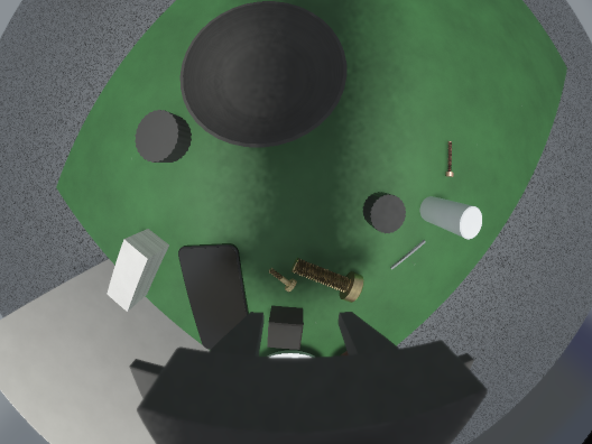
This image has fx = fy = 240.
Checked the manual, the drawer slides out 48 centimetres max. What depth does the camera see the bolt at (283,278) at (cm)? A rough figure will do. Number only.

24

